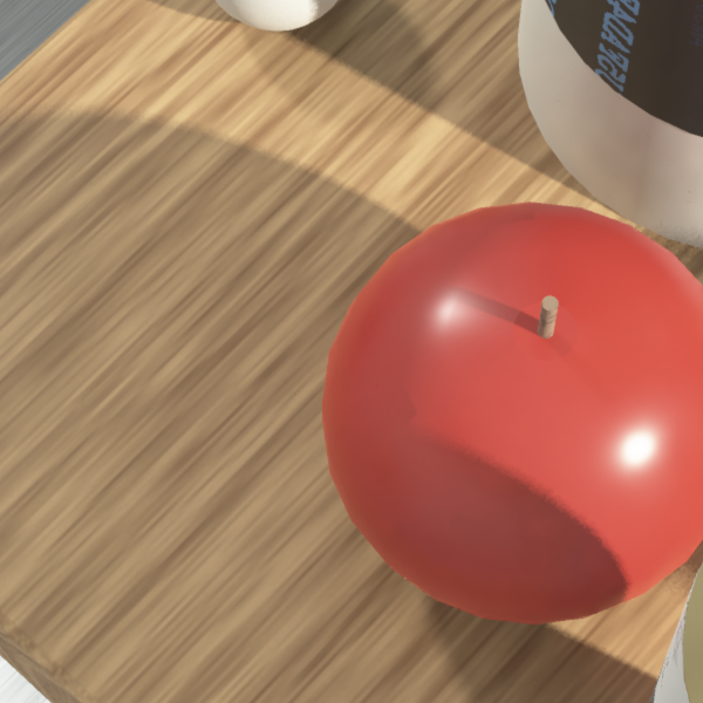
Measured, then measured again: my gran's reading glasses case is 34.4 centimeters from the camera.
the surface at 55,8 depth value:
158.7 centimeters
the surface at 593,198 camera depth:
48.1 centimeters
